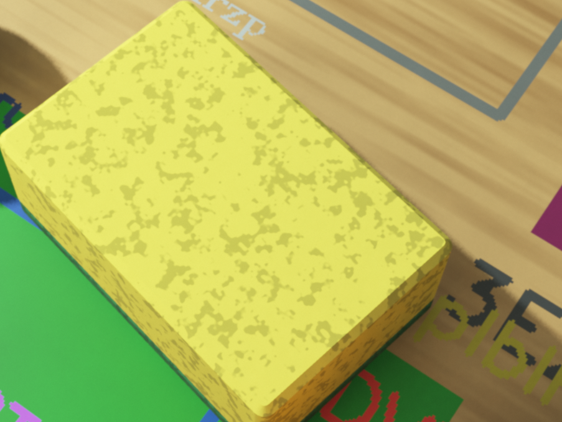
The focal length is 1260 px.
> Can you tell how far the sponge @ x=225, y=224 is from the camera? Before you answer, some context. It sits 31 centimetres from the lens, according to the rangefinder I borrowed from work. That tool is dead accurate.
31 centimetres
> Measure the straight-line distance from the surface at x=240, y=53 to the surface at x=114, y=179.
4.9 centimetres
